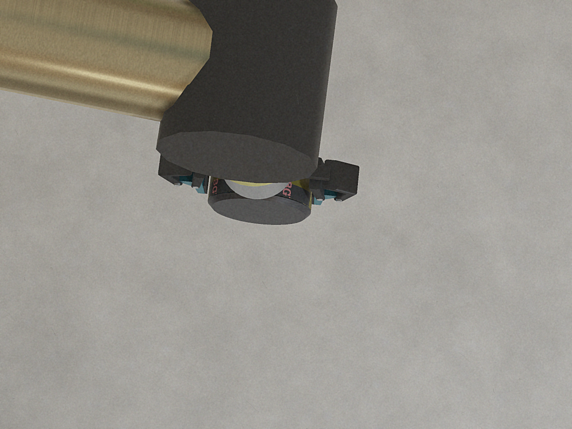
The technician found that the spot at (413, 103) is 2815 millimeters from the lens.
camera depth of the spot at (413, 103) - 2815 millimeters
